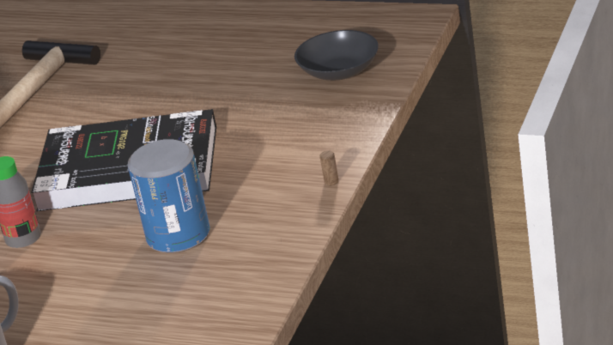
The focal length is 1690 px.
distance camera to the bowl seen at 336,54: 2.22 meters
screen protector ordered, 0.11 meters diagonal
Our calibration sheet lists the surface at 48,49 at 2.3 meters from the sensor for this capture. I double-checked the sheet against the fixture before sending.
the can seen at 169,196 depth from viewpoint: 1.84 meters
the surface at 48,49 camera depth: 2.3 meters
